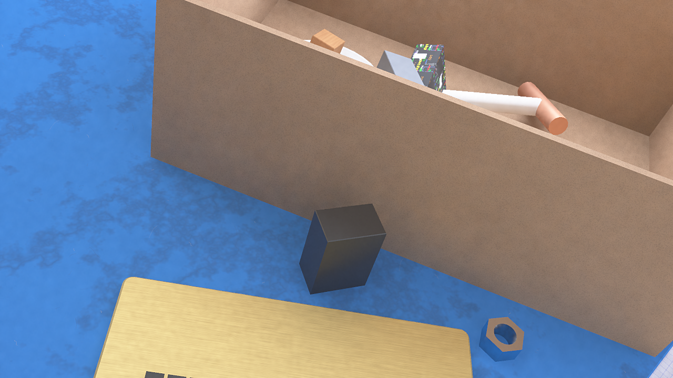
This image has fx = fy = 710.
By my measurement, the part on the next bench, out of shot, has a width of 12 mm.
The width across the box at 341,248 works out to 86 mm.
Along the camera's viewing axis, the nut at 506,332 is 741 mm out.
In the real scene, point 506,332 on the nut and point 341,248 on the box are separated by 204 mm, point to point.
